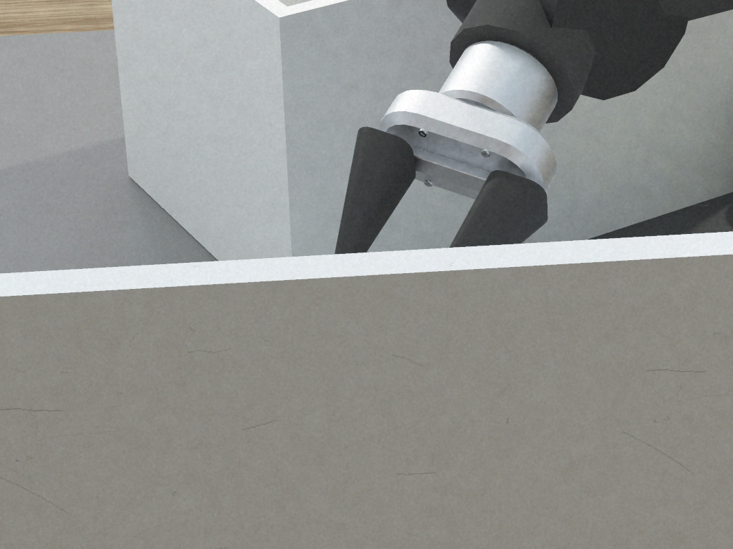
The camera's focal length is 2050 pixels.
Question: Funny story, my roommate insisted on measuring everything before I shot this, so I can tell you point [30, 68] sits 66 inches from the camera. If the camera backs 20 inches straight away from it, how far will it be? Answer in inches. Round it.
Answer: 86

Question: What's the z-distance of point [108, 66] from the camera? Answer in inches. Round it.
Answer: 66

